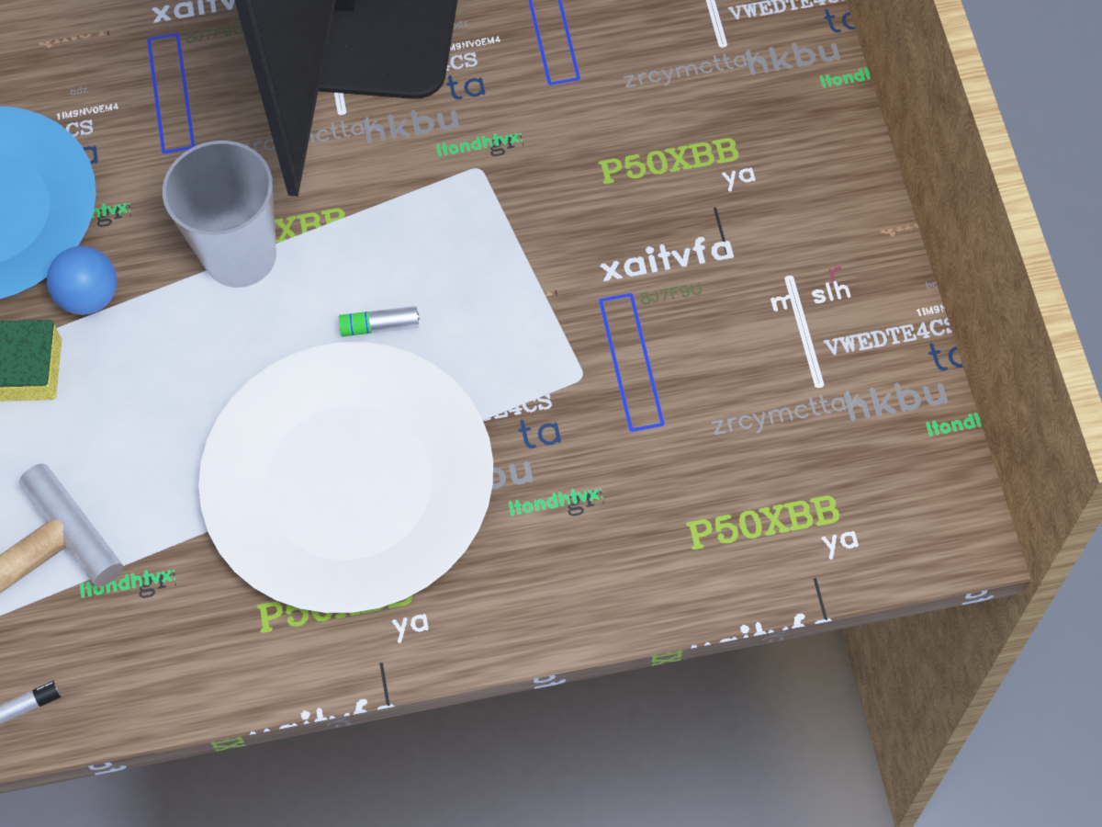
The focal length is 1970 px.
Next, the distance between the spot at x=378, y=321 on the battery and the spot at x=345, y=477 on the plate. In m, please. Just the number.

0.14

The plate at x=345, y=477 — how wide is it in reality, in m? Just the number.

0.23

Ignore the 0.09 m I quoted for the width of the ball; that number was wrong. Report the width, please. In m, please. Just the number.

0.06

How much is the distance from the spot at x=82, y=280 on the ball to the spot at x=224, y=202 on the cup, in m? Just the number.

0.14

